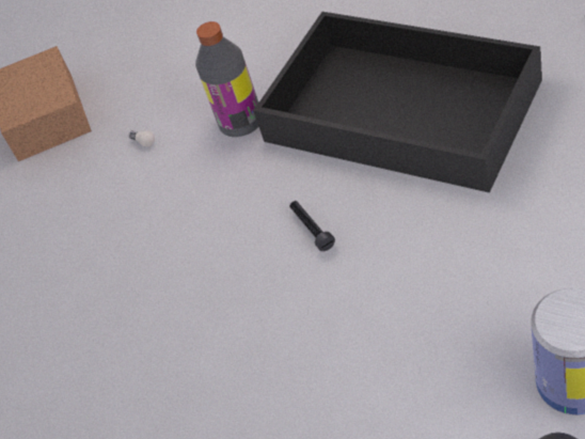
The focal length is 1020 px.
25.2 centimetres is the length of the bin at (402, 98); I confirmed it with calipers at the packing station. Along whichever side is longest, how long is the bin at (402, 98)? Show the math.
Real size = 25.2 cm (given)
There's nothing to calculate: the length is 25.2 cm.
